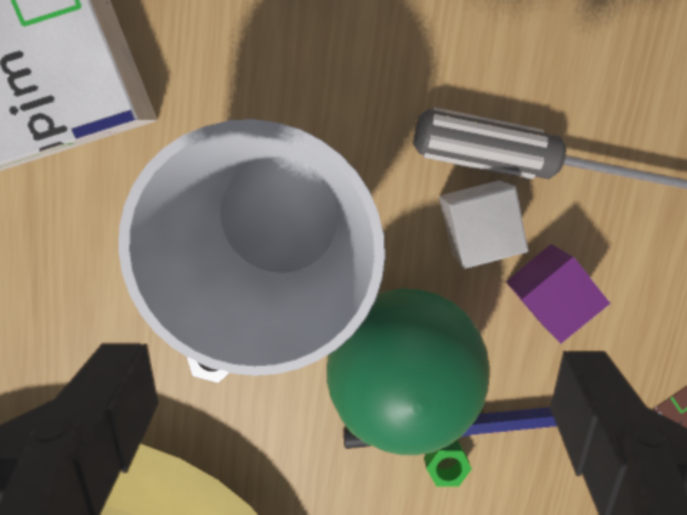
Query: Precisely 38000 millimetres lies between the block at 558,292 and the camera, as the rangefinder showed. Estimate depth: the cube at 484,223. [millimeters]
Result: Its depth is about 230 millimetres.
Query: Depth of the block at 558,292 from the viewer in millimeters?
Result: That 38000 millimetres doesn't fit this picture. I'd estimate 237 millimetres.
